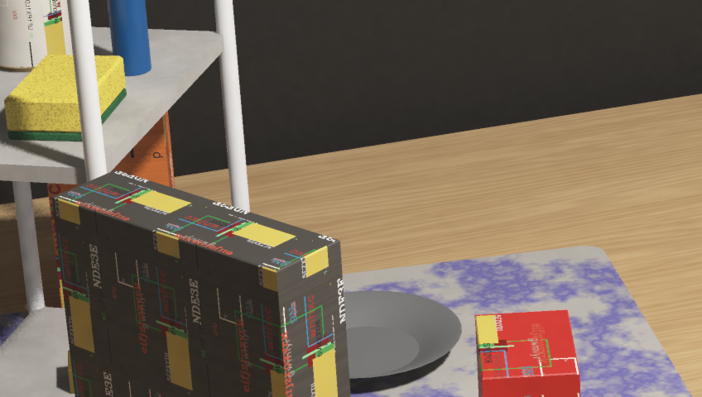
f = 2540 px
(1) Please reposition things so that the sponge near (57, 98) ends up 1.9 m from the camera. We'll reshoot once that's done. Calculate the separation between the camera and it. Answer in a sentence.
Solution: The camera is separated from the sponge near (57, 98) by 1.7 m.
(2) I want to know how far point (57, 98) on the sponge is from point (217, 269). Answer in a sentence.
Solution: In the real scene, point (57, 98) on the sponge and point (217, 269) are separated by 0.3 m, point to point.
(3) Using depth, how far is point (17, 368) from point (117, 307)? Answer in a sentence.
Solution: The segment joining point (17, 368) and point (117, 307) has a length of 0.4 m.
